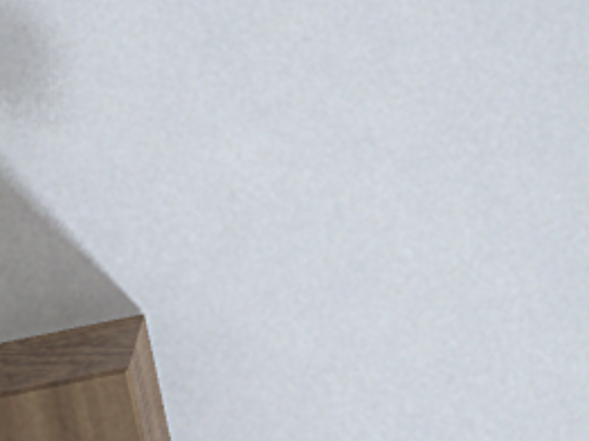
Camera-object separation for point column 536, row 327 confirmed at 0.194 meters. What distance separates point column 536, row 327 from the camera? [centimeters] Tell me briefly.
That's given as 19.4 cm.
